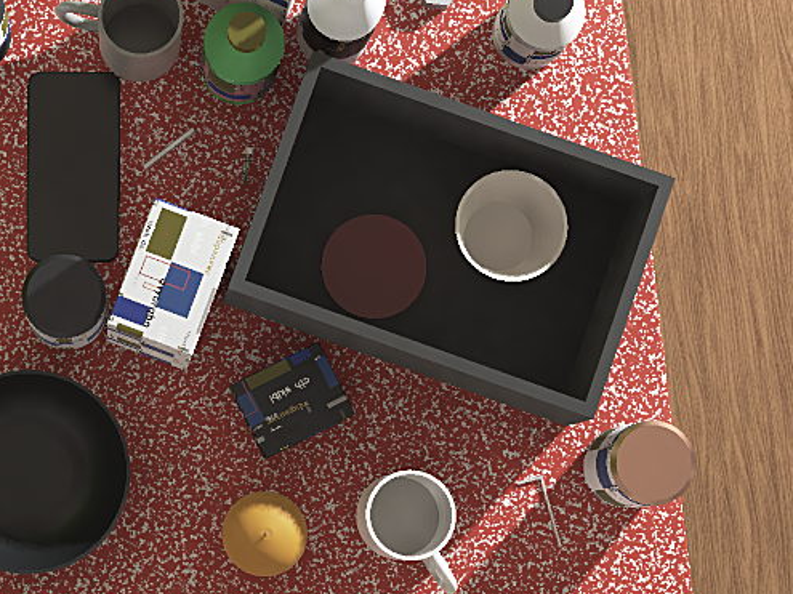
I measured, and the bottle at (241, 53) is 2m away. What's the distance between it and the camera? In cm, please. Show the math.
Distance from the camera = 200.0 cm, as given
Answer: 200.0 cm
